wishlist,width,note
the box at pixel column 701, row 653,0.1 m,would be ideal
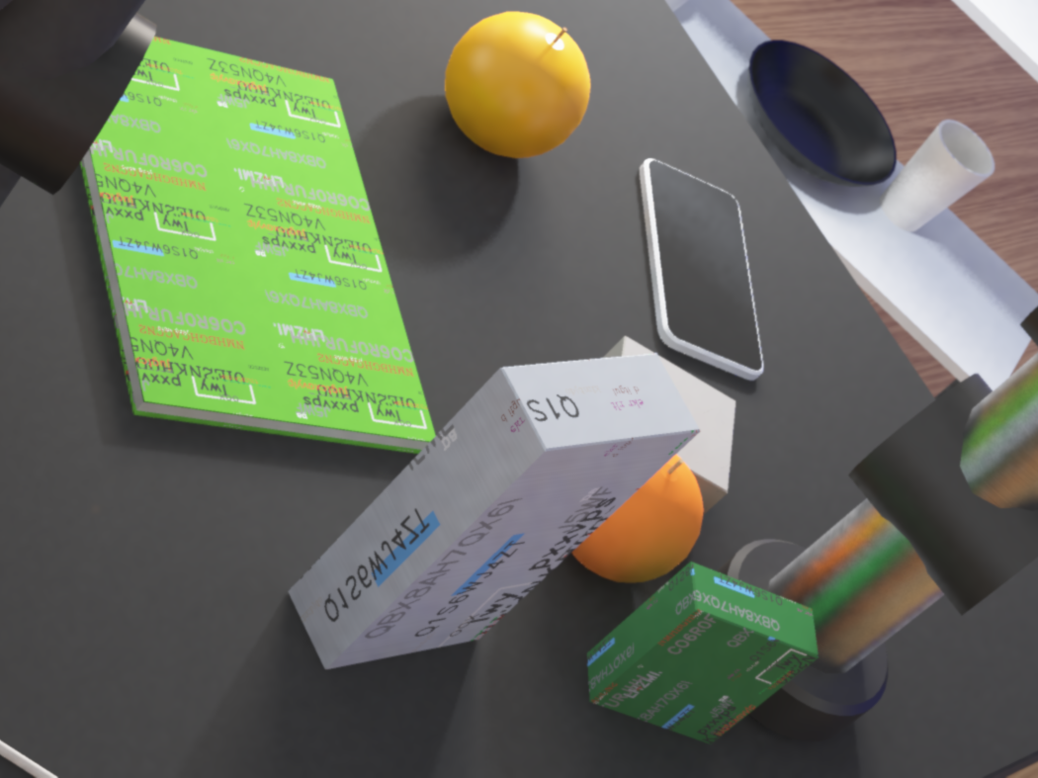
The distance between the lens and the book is 1.21 m.
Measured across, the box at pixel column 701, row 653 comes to 0.09 m.
